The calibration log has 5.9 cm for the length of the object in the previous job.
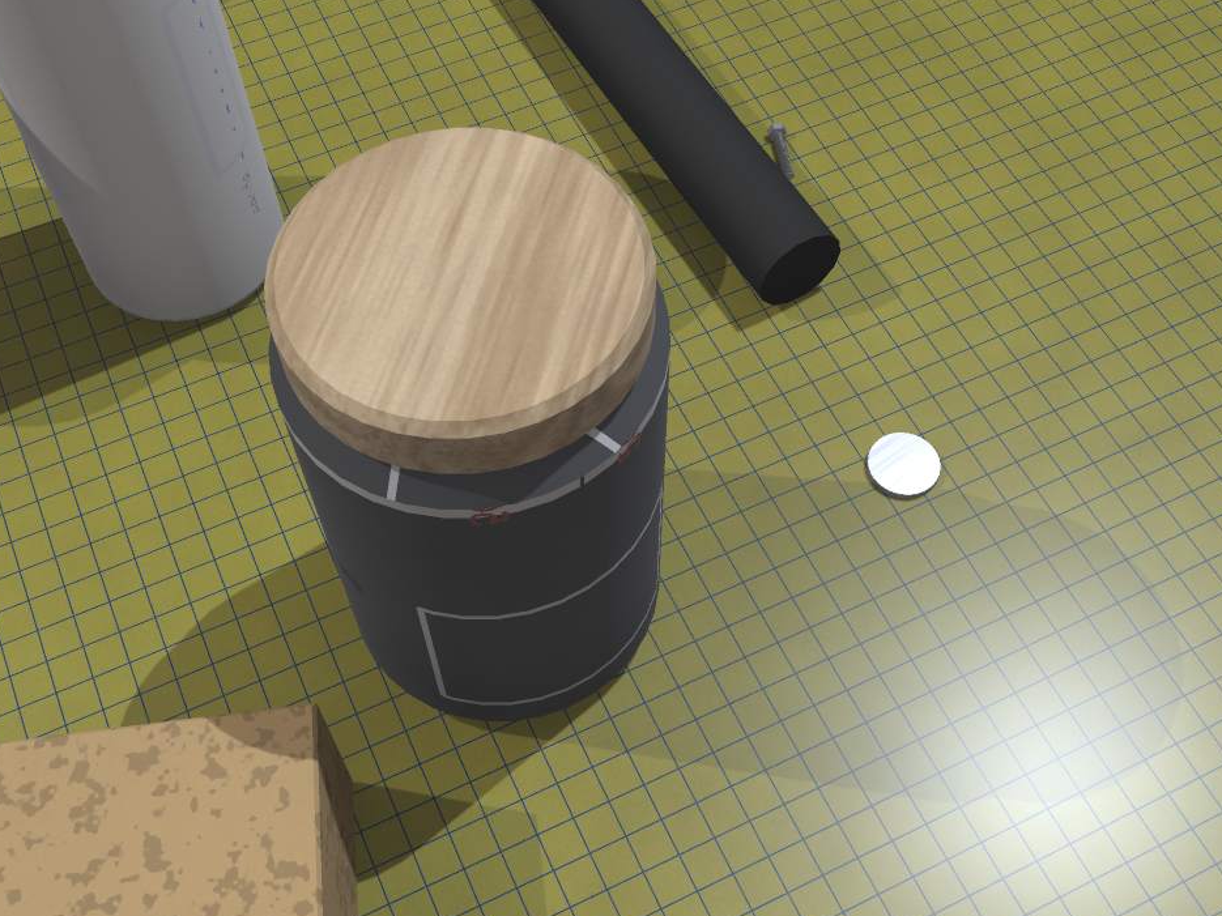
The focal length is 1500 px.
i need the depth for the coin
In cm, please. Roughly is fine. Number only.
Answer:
37
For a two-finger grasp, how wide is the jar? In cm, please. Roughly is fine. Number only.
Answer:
7
